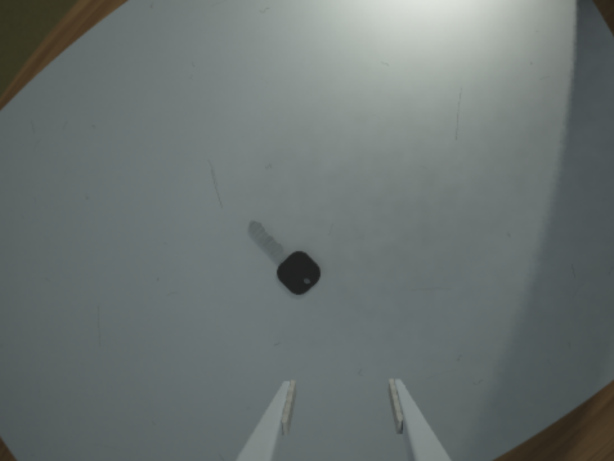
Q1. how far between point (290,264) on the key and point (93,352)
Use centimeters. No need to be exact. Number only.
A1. 16

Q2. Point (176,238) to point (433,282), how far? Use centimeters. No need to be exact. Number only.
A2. 16

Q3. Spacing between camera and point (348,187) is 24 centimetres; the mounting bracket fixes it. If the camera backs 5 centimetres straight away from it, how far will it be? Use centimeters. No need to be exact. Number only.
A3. 29

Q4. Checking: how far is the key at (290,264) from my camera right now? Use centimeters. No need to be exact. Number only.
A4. 24

